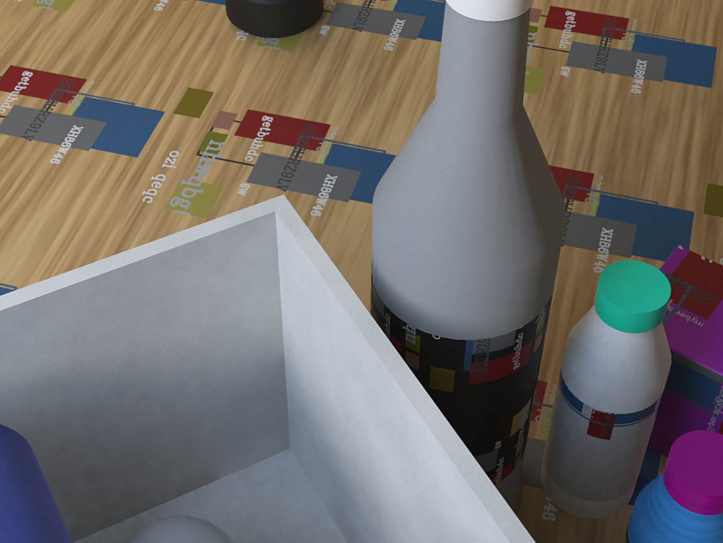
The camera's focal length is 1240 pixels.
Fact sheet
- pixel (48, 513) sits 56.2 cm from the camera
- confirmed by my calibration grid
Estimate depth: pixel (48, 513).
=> 56.2 cm
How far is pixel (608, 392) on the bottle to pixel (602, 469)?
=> 6.9 cm
